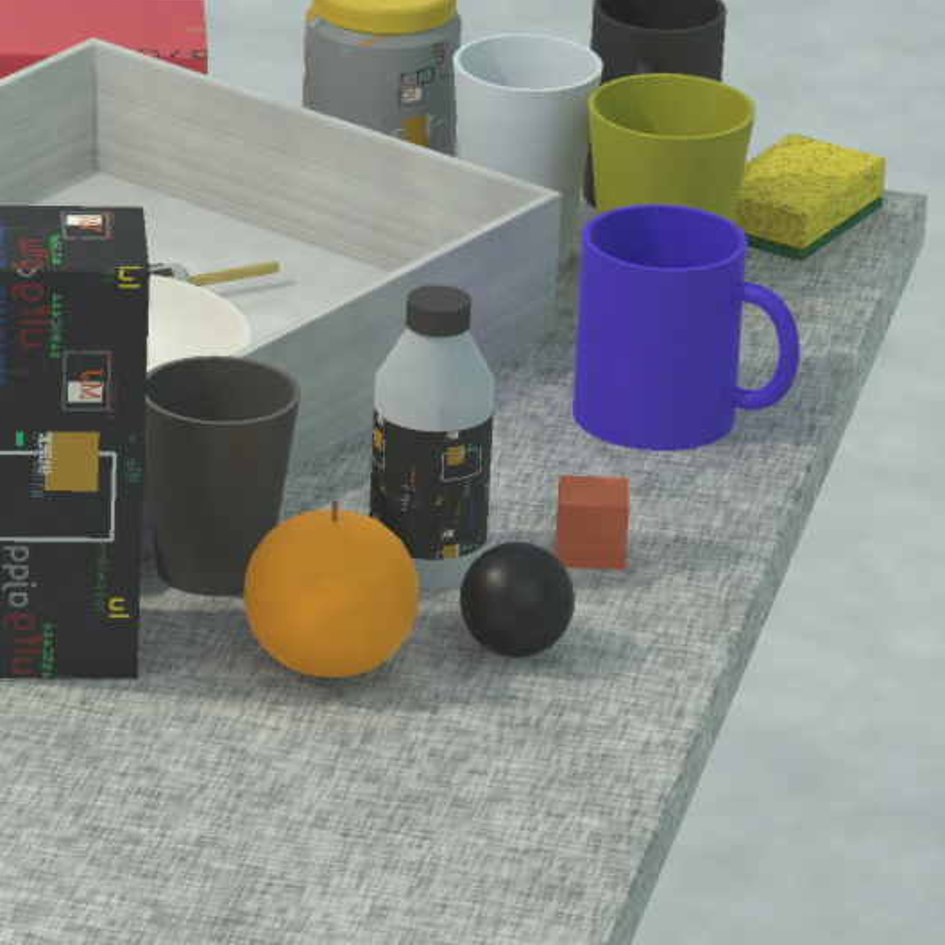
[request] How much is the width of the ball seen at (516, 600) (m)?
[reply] ~0.05 m
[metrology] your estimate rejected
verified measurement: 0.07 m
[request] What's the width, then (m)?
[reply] 0.07 m
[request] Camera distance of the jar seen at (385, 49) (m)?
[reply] ~5.4 m
